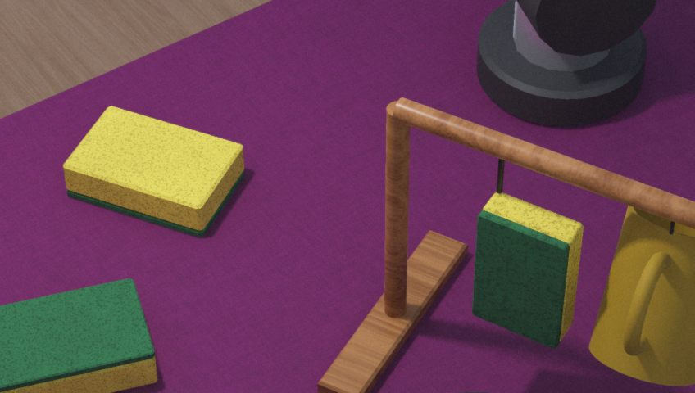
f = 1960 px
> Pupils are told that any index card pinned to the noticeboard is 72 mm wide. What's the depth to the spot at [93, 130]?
1423 mm
